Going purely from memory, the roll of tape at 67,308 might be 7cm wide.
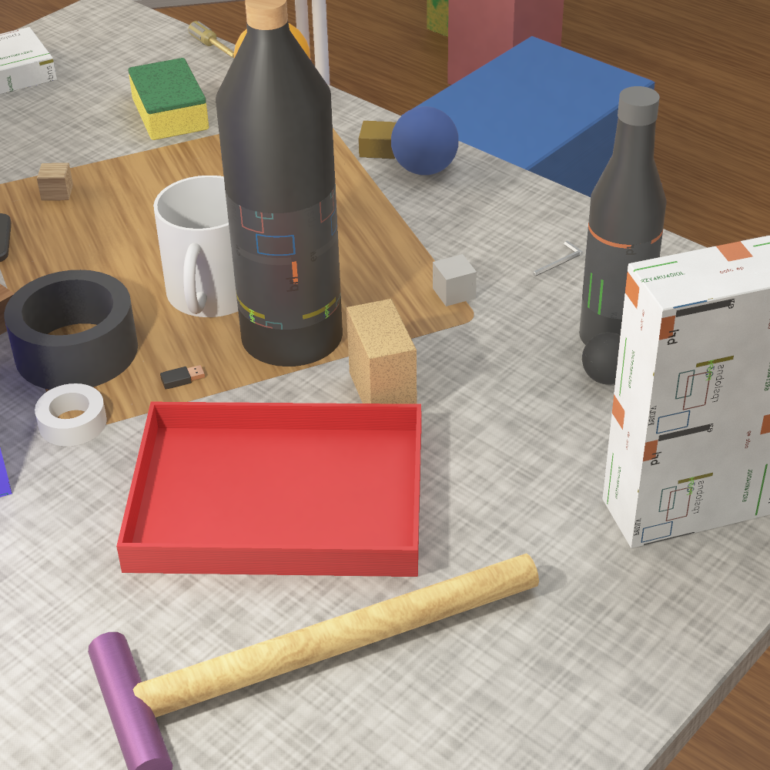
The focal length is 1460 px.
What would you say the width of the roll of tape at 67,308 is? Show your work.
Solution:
Distance ≈ 121.1 cm
Opposite edges: (9, 340), (133, 319)
Size in the image = sqrt((133 - 9)^2 + (340 - 319)^2) = 126 px
Actual size = distance * size in the image / focal length = 121.1 * 126 / 1460 = 10.5 cm
